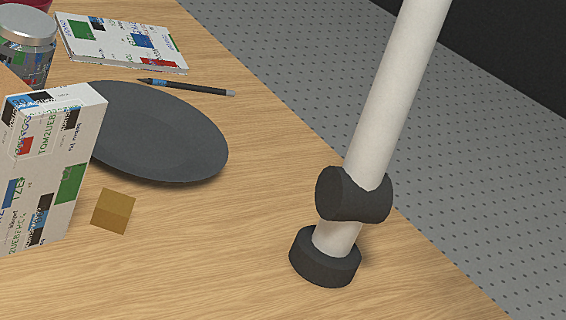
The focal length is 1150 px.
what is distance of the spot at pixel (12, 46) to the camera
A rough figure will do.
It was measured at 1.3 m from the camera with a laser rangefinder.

1.3 m

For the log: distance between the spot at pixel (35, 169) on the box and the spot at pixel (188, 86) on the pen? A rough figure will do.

0.49 m

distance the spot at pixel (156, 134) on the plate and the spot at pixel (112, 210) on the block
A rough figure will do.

0.22 m

